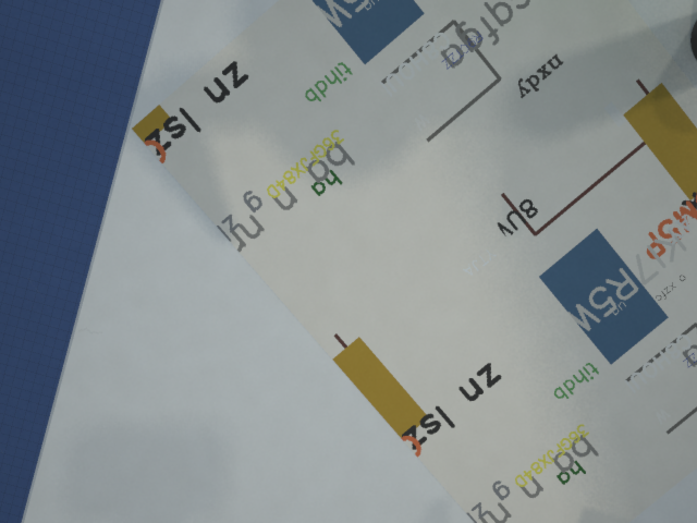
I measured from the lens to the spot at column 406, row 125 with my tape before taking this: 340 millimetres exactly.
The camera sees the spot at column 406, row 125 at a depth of 340 millimetres.
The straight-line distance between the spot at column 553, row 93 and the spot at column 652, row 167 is 76 millimetres.
